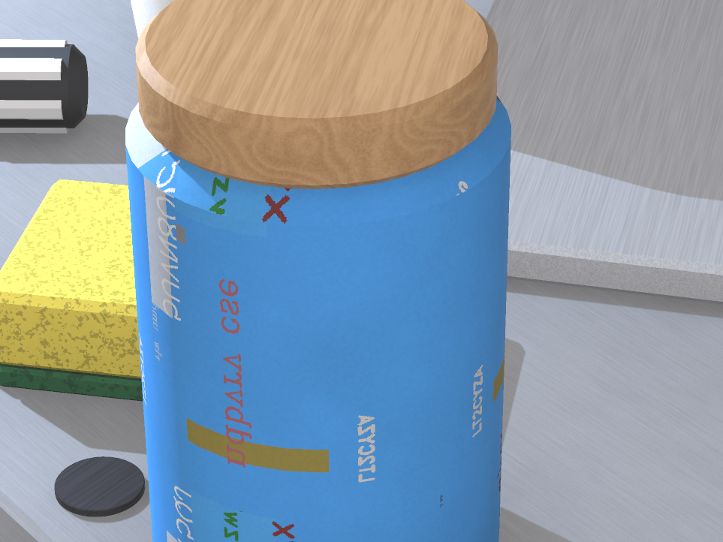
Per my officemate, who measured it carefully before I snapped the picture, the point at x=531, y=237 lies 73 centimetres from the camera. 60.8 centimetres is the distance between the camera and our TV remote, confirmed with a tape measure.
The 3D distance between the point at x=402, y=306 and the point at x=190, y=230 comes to 5 centimetres.
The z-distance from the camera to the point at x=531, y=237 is 73 centimetres.
